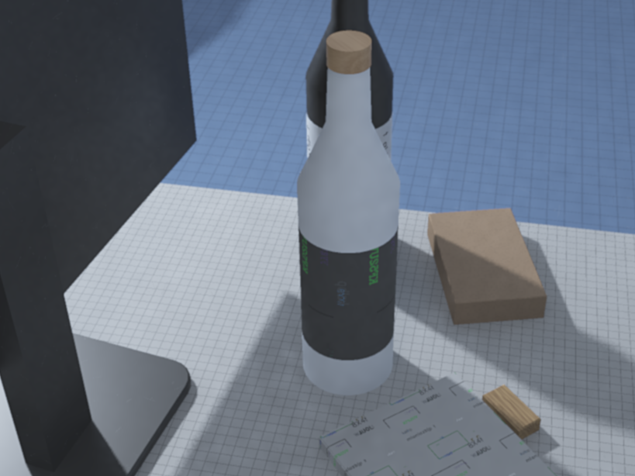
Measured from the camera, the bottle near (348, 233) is 728 mm away.
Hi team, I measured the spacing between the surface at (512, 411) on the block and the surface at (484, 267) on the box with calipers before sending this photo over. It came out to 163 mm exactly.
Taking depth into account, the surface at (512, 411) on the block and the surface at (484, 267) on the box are 163 mm apart.
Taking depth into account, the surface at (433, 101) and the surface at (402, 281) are 1801 mm apart.
